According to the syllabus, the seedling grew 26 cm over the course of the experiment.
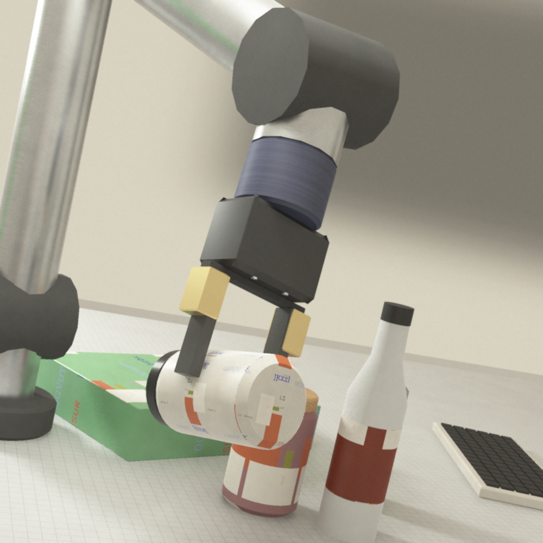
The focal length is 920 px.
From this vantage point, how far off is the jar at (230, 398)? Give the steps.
Physical size ≈ 6.6 cm
Endpoints: (217, 440), (234, 351)
Size in the image = √((234 - 217)² + (440 - 351)²) = 91 px
Depth = focal length × physical size / size in the image = 920 × 6.6 / 91 = 66.7 cm
